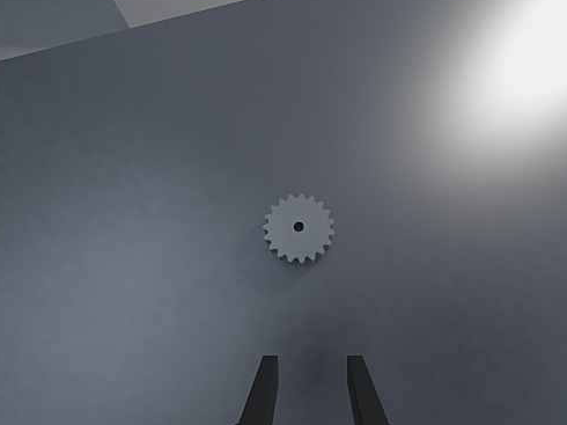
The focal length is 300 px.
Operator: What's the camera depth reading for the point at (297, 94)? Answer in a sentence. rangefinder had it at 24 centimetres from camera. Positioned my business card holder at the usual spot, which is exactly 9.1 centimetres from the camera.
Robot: The camera sees the point at (297, 94) at a depth of 24 centimetres.
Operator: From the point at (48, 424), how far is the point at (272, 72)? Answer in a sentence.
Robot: Taking depth into account, the point at (48, 424) and the point at (272, 72) are 27 centimetres apart.
